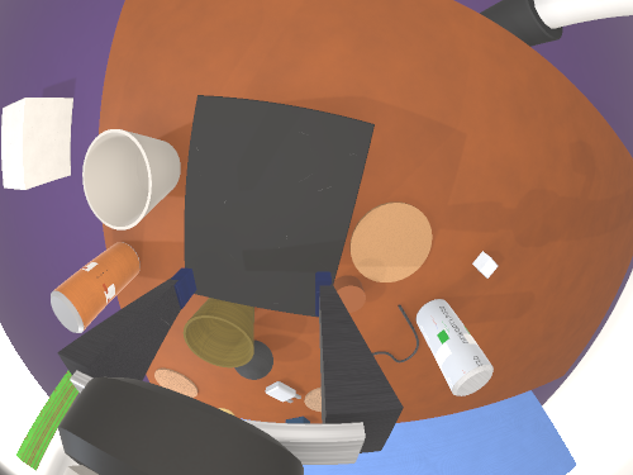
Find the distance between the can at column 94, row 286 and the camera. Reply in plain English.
I'd estimate 18.9 cm.
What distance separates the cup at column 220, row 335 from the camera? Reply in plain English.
Maybe 28.5 cm.
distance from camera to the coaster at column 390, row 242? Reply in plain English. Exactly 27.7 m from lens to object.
Roughly 27.7 cm. The 27.7 m figure must have the wrong number or unit.
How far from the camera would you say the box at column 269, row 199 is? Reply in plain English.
Roughly 16.1 cm.
